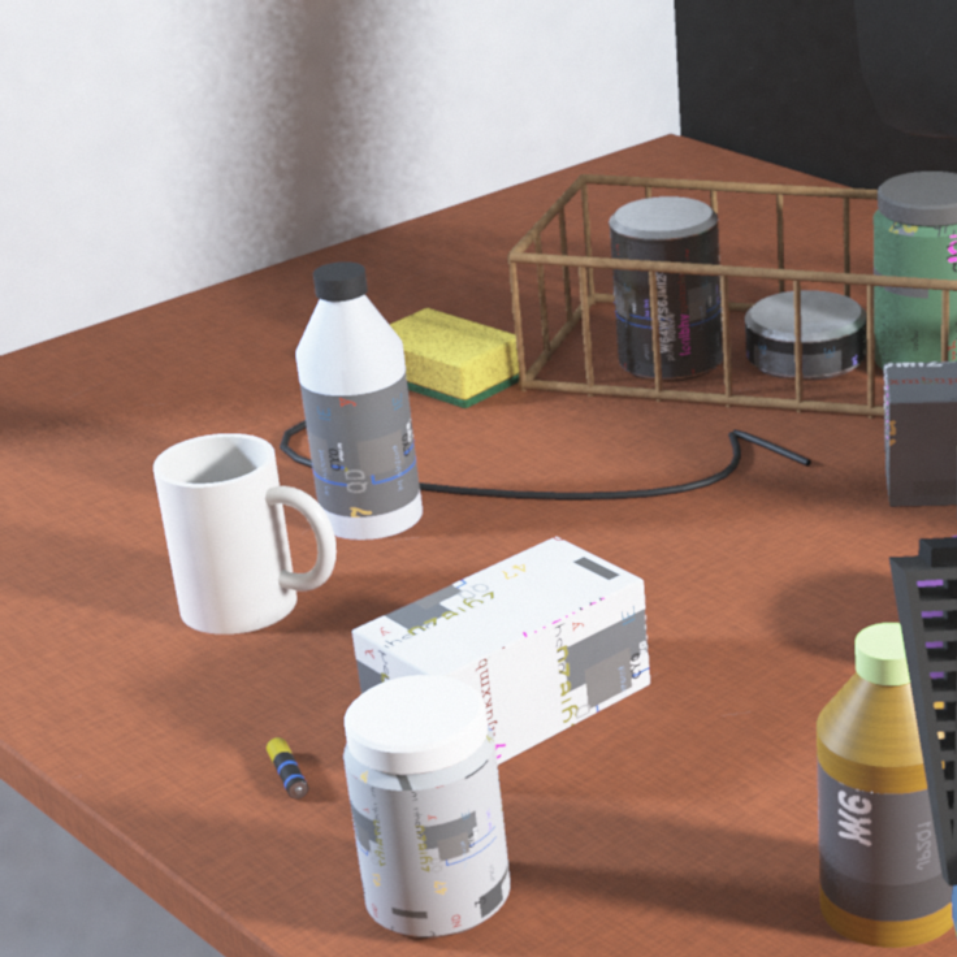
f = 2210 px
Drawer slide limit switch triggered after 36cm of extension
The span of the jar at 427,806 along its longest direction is 12cm.
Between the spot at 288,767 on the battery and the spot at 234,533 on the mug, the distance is 17cm.
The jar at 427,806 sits 96cm from the camera.
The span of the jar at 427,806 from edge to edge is 6cm.
